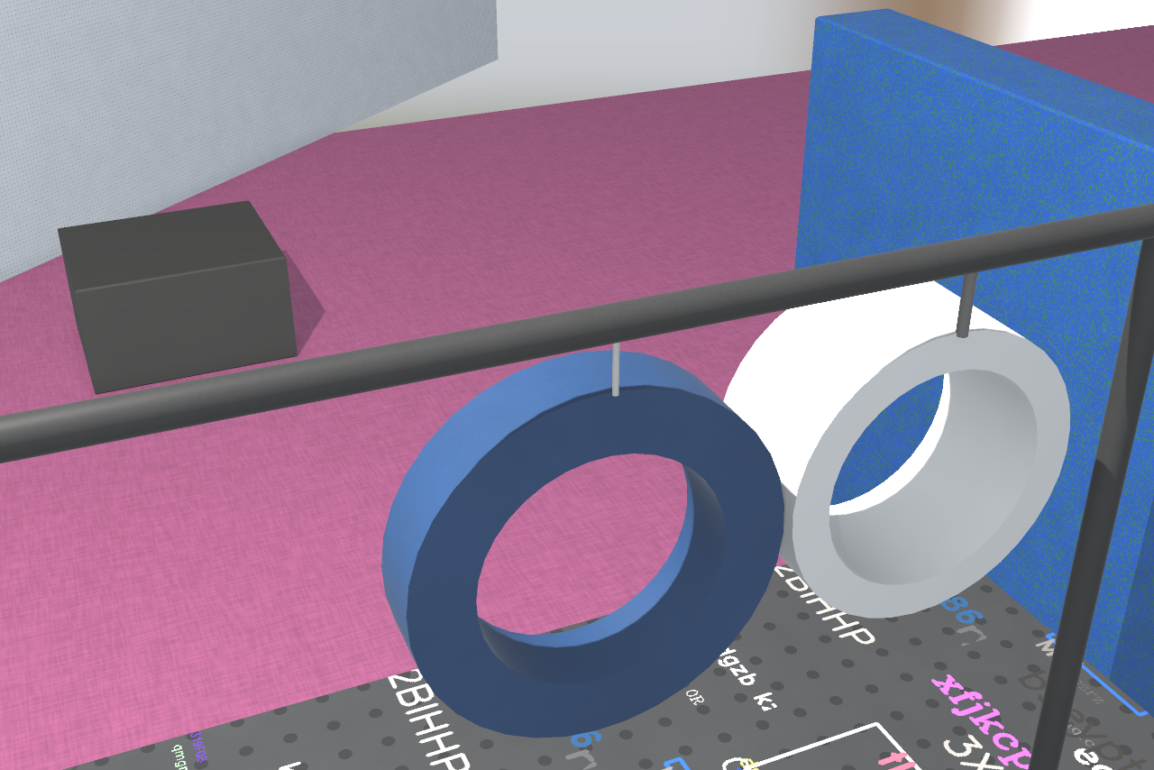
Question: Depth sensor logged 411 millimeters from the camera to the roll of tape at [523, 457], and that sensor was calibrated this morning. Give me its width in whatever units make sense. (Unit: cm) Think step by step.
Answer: Depth = 41.1 cm, as given
Opposite edges: (436, 694), (717, 396)
Span in pixels = sqrt((717 - 436)**2 + (694 - 396)**2) = 410 px
Focal length ~ 1340 px
Real span = depth * span in pixels / focal length = 41.1 * 410 / 1340 = 12.6 cm
